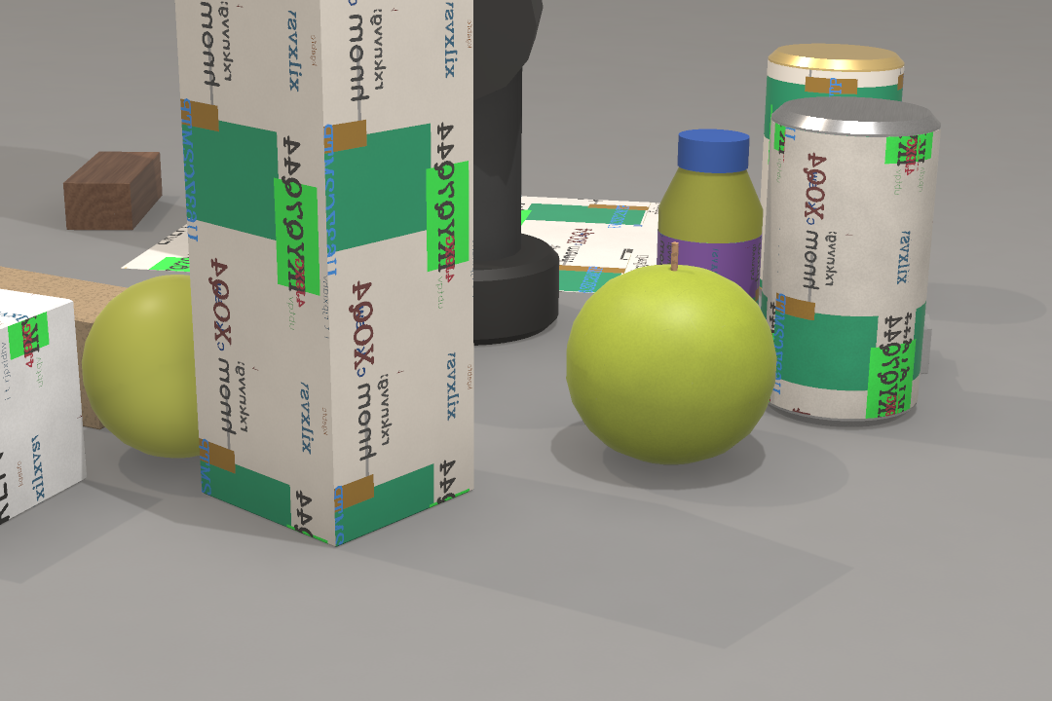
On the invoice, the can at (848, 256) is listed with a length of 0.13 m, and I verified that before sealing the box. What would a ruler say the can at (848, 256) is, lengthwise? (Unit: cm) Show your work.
Physical span ≈ 13.0 cm (your figure)
No estimate is needed, so the answer is 13.0 cm.
